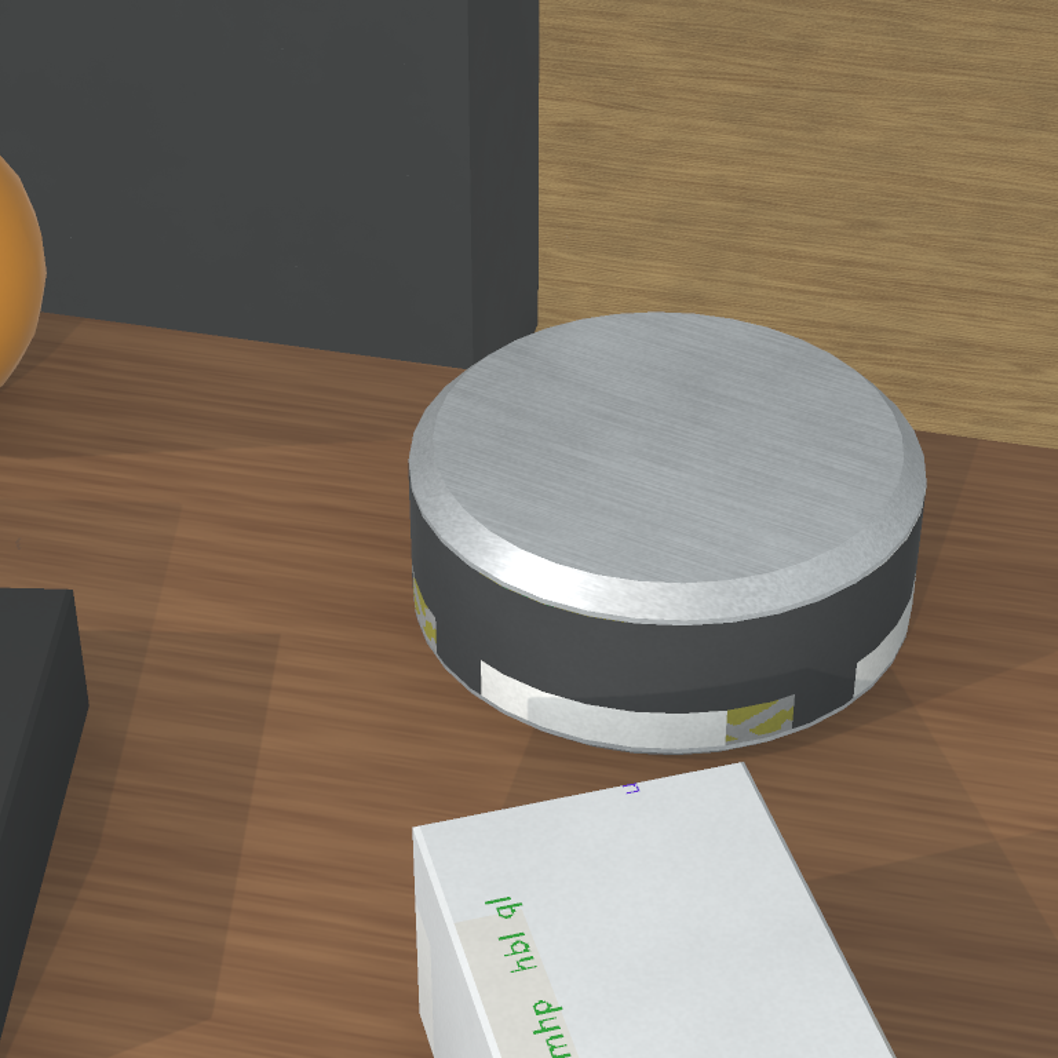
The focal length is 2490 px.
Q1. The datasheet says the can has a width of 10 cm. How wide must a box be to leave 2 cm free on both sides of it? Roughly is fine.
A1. That comes to 14 cm.

